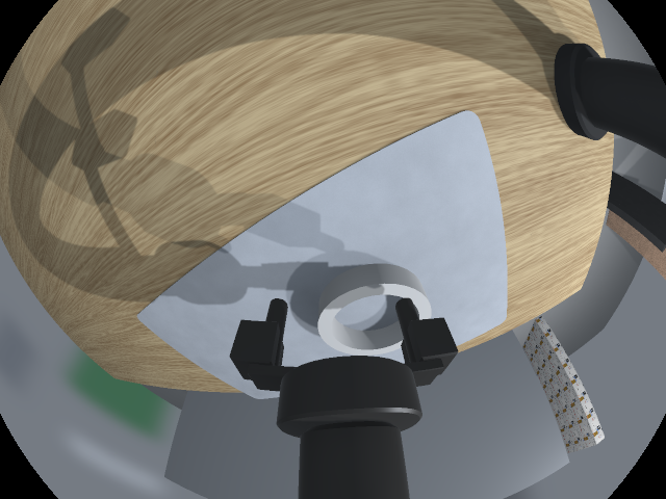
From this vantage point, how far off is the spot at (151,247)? Roughly 17.1 centimeters.
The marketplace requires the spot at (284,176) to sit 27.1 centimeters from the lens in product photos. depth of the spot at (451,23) Roughly 8.1 centimeters.
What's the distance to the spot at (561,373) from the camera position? Roughly 104.8 centimeters.
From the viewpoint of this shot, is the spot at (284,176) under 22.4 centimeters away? Yes.
